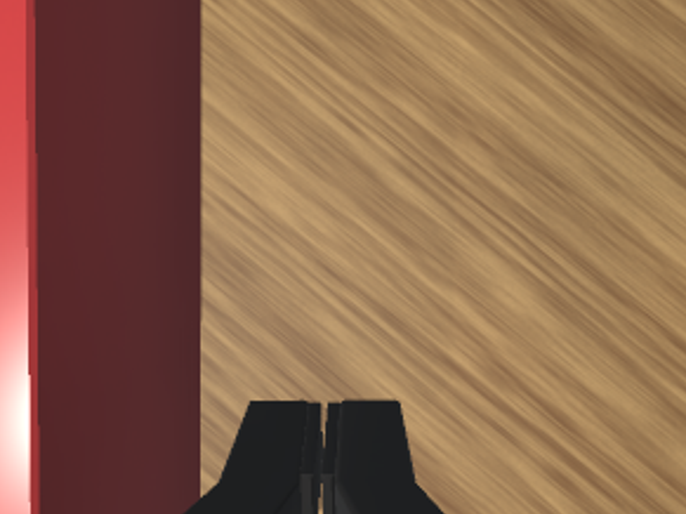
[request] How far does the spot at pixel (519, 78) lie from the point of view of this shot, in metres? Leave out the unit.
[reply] 0.182
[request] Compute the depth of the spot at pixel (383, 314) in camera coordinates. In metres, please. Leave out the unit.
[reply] 0.194
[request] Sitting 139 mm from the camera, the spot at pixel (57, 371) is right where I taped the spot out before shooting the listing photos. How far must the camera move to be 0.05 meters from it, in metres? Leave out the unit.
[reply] 0.089
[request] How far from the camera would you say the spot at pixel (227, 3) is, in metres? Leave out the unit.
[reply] 0.19
